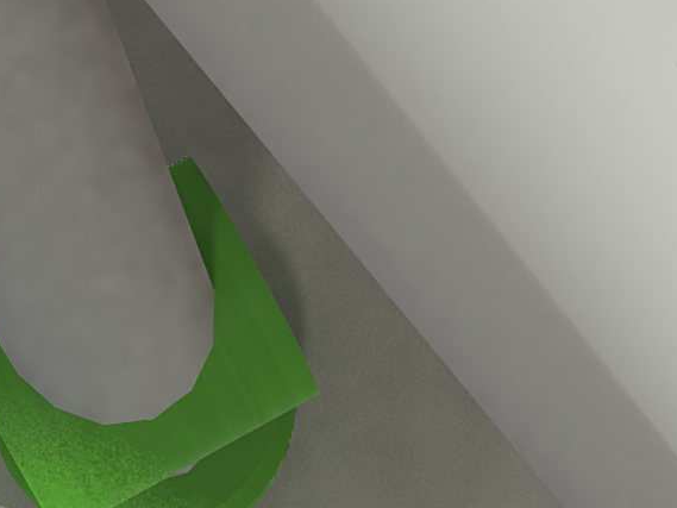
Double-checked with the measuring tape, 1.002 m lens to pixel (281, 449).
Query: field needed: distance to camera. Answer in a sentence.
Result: It's 1.002 m.
